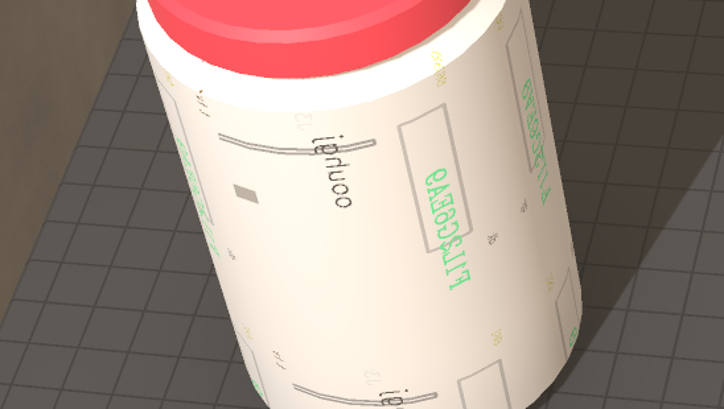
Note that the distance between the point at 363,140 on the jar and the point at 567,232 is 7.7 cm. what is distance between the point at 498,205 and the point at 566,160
Straight line: 9.2 cm.
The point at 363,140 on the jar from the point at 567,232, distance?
It's 7.7 cm, as stated.
